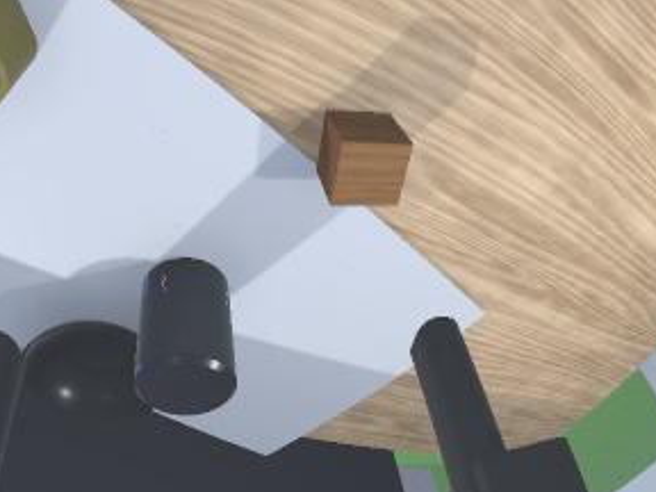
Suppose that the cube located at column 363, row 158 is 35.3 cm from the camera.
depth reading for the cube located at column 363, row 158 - 35.3 cm
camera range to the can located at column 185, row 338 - 36.5 cm
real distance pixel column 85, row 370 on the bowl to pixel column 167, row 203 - 23.1 cm
